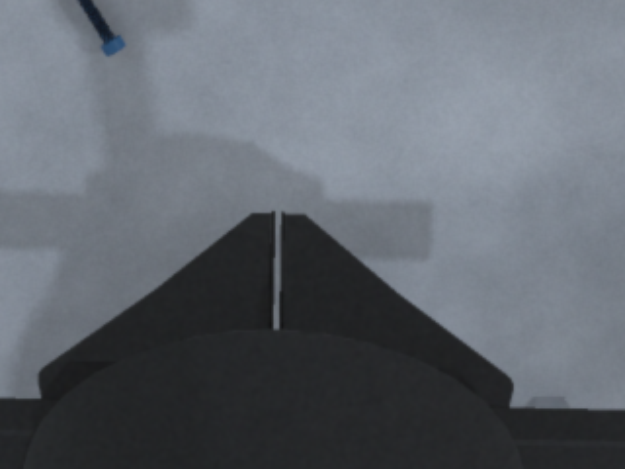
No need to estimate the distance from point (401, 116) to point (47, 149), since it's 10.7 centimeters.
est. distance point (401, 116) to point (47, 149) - 10.7 centimeters
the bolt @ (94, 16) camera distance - 23.8 centimeters
